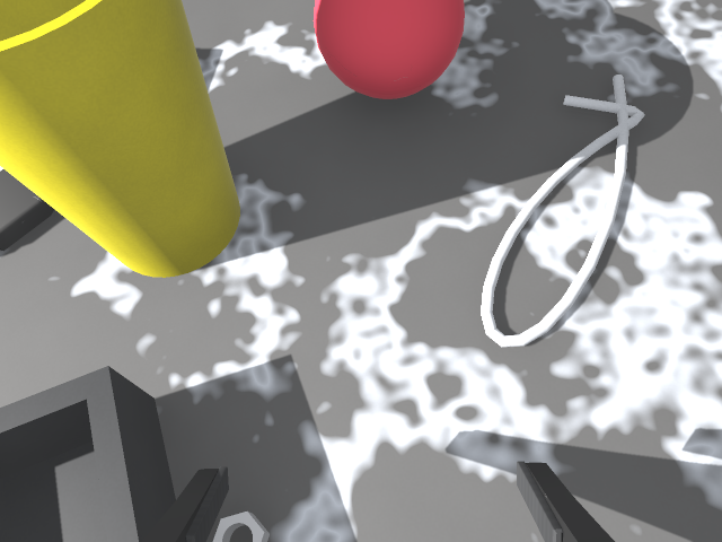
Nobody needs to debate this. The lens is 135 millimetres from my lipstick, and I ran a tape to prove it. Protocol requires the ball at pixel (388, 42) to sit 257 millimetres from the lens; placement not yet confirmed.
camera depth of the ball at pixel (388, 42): 193 millimetres.
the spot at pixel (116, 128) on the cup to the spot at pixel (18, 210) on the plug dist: 105 millimetres.
